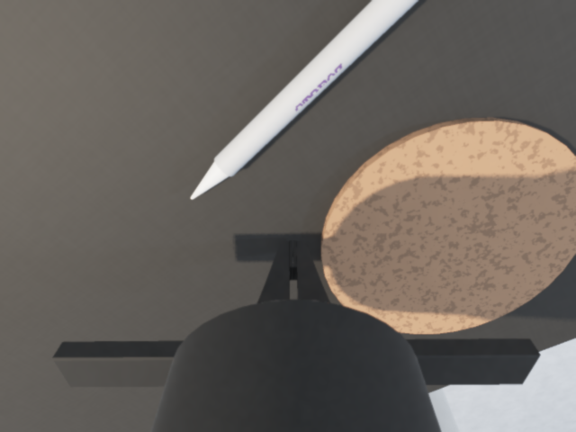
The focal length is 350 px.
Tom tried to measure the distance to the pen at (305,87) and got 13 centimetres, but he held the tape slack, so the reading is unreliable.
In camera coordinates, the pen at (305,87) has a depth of 10 centimetres.
